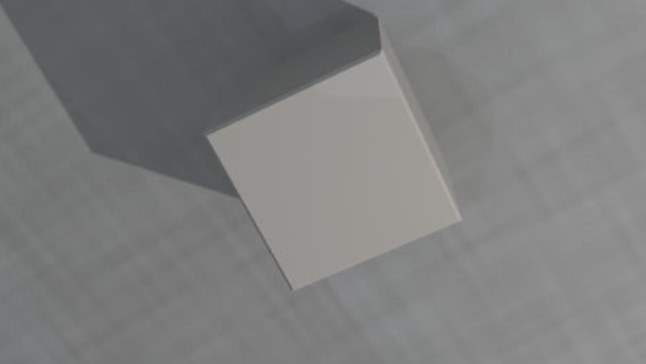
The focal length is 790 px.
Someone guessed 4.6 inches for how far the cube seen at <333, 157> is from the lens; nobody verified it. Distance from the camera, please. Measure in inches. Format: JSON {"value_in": 5.5}
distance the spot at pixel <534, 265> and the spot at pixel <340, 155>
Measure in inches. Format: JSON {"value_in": 2.7}
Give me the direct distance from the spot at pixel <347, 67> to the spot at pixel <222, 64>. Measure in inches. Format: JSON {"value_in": 1.8}
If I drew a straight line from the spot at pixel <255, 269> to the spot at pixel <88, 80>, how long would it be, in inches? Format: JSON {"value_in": 2.3}
